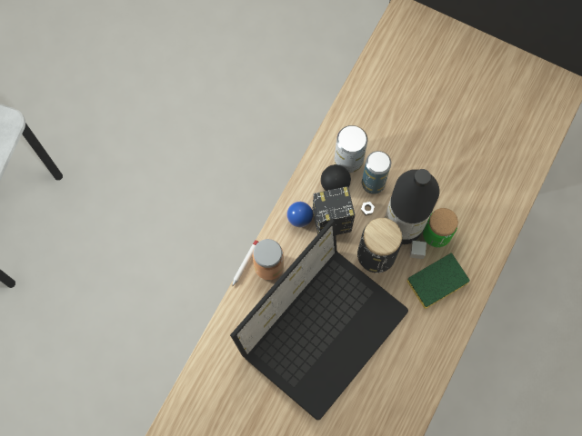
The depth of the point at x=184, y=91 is 9.9 feet.
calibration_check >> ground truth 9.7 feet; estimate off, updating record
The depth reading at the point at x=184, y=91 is 9.7 feet.
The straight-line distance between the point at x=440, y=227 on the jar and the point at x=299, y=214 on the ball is 1 foot.
